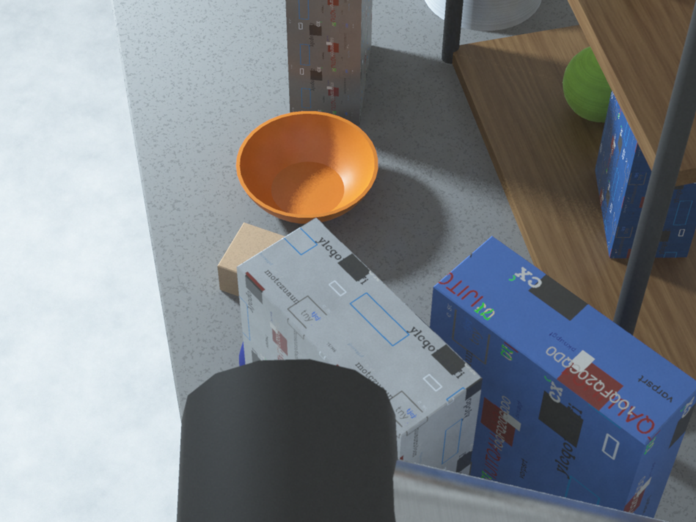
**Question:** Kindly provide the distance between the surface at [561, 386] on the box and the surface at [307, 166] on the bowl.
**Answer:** 43.5 cm

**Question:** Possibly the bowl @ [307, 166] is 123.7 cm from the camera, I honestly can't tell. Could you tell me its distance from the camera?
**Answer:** 123.1 cm

